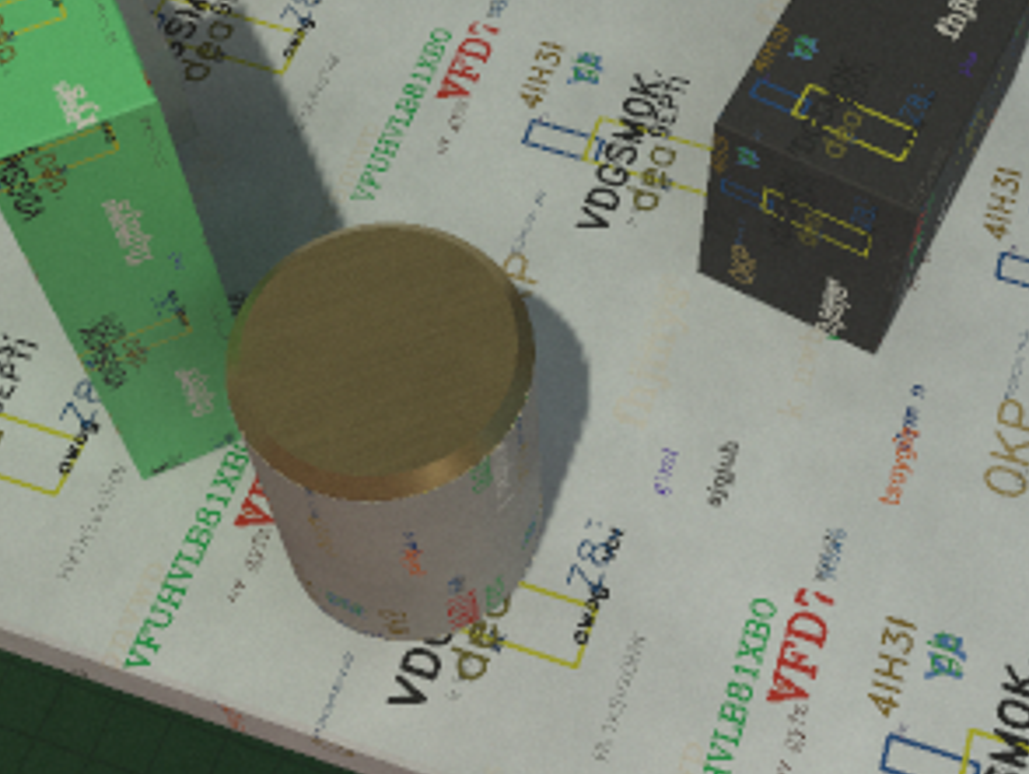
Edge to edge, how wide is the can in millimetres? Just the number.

69

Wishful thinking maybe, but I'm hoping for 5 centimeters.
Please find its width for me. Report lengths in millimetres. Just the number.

69

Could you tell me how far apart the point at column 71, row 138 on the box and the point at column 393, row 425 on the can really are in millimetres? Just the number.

97

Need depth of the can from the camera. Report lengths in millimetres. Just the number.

402

